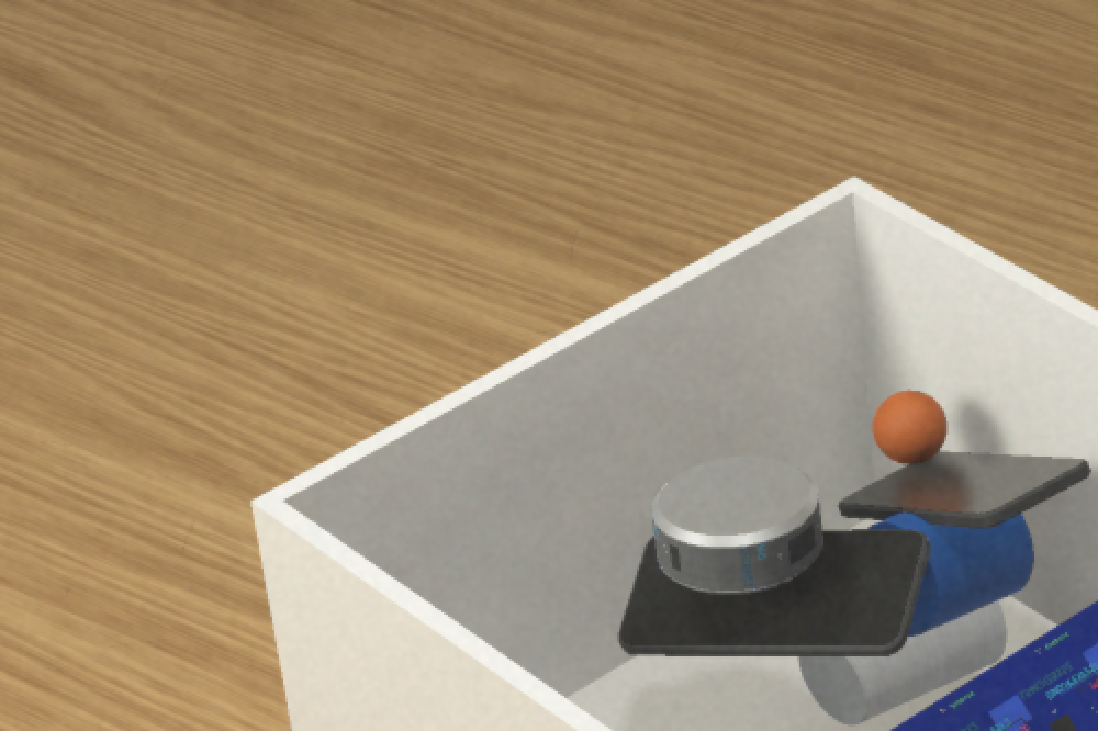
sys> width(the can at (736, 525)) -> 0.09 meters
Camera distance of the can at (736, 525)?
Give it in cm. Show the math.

True size ≈ 9.0 cm (as stated)
Edges: (656, 534), (820, 516)
Size in pixels = √((820 - 656)² + (534 - 516)²) = 165 px
Focal length ≈ 4360 px
Distance = focal length × true size / size in pixels = 4360 × 9.0 / 165 = 237.8 cm
